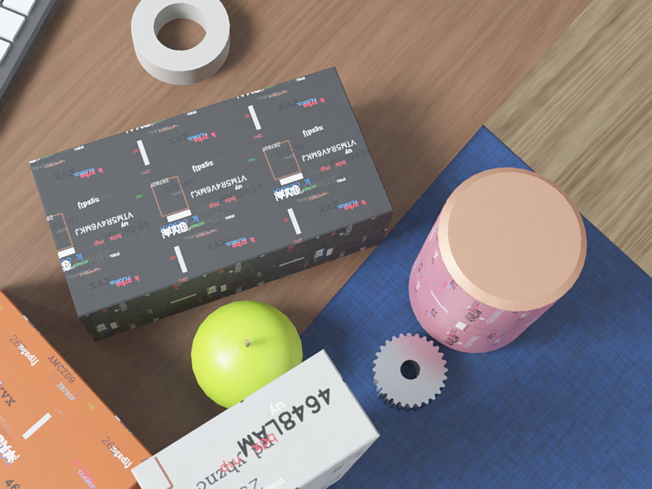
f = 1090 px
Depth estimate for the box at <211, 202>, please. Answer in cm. approx. 57.3 cm
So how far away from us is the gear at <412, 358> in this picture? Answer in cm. approx. 60.2 cm
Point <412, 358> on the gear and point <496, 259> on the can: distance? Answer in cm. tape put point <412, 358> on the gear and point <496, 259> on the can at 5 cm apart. 5 cm
